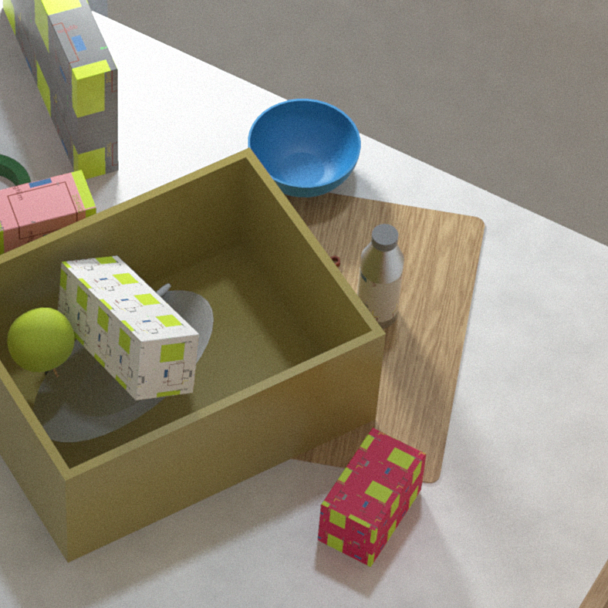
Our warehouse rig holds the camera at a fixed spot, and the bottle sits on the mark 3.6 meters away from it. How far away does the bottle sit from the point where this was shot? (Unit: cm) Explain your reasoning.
Depth = 360.0 cm (from the question)
There's nothing to calculate: the depth is 360.0 cm.
